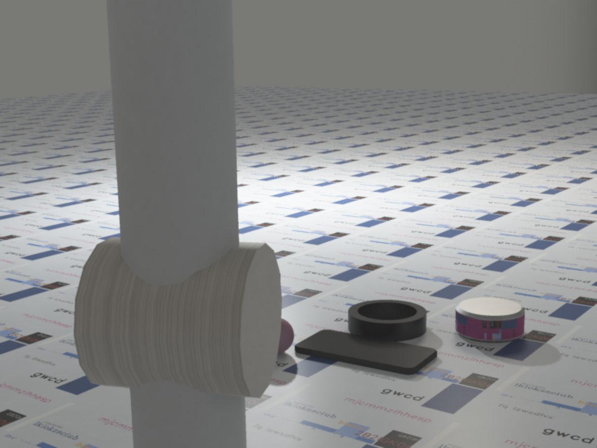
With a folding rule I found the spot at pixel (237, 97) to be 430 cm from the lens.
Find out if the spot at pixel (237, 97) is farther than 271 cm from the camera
Yes.
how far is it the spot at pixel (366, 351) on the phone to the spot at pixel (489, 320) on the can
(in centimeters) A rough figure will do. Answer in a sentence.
It comes to 12 cm.
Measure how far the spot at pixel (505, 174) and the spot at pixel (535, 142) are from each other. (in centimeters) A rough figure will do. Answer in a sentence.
I get 59 cm.
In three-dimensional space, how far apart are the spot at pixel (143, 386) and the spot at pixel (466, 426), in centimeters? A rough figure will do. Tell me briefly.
28 cm
